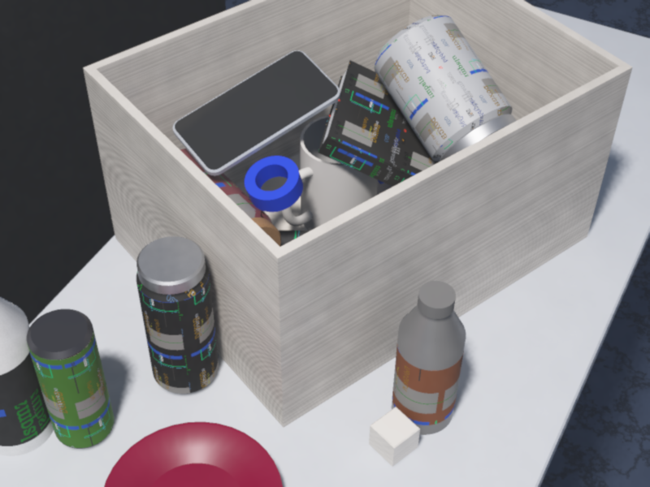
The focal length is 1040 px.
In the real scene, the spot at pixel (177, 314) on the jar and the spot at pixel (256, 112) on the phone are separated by 238mm, point to point.
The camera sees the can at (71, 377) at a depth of 839mm.
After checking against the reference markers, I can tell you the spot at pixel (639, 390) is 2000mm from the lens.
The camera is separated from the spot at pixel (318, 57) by 1087mm.
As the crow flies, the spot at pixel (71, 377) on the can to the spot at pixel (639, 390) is 1442mm.
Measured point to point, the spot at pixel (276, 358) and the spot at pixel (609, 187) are 476mm apart.
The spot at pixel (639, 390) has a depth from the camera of 2000mm.
